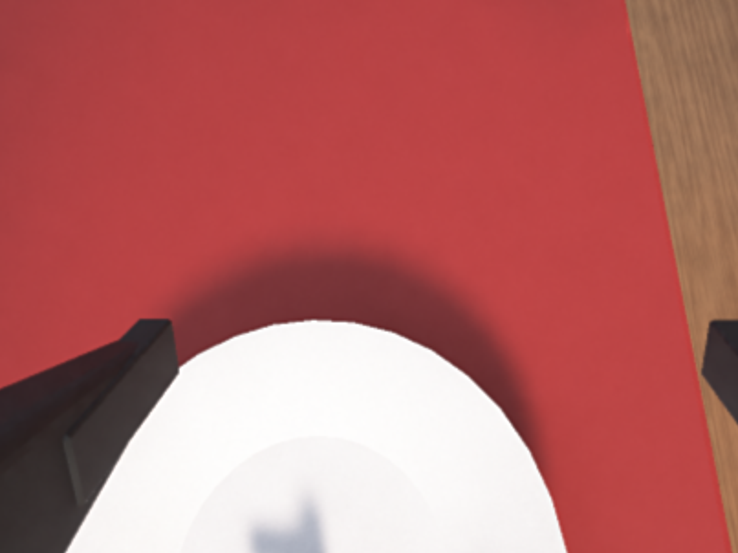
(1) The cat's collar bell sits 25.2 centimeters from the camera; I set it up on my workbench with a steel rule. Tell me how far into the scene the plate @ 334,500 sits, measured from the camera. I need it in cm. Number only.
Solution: 20.3
